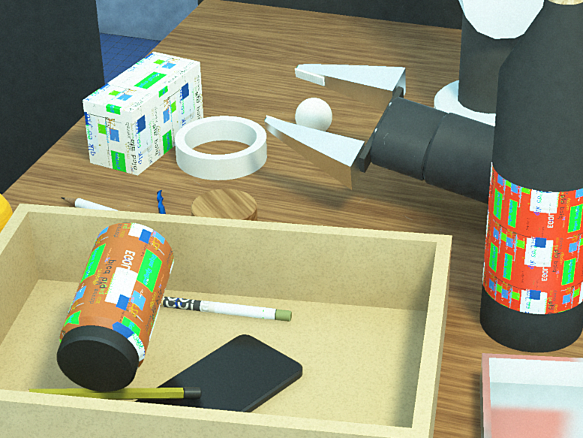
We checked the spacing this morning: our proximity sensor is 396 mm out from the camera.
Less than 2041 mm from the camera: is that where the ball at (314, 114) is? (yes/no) Yes.
